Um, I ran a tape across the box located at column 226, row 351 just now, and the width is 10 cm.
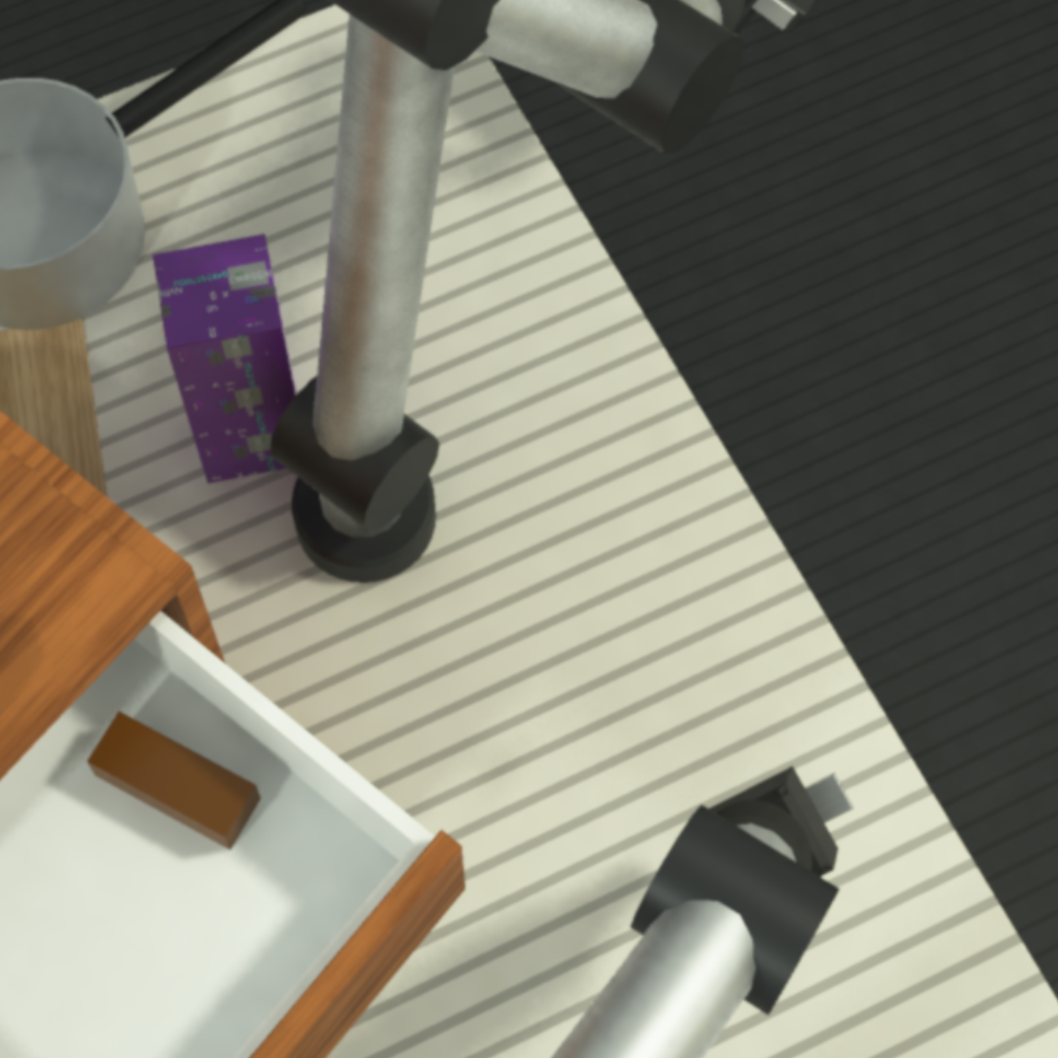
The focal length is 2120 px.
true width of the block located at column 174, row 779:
4 cm.
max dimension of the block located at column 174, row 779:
11 cm.
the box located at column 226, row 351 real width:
10 cm.
